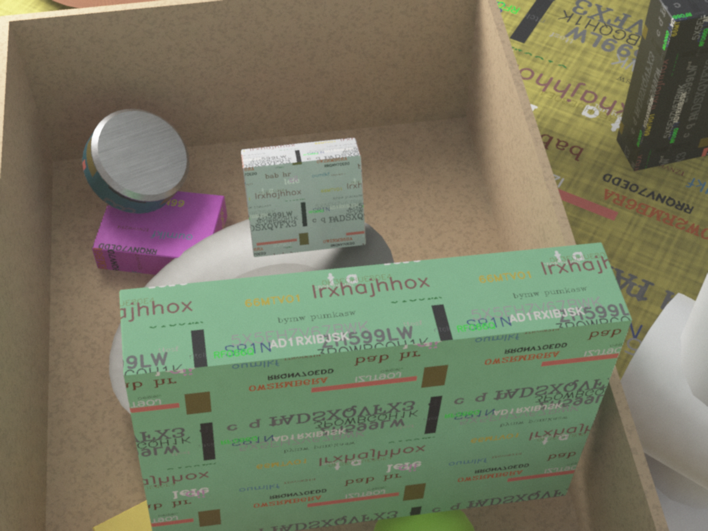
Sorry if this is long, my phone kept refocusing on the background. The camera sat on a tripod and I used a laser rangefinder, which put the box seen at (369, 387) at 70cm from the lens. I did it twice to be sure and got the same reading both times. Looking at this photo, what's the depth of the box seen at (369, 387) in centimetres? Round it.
70

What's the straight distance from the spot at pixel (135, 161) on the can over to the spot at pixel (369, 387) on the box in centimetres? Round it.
43

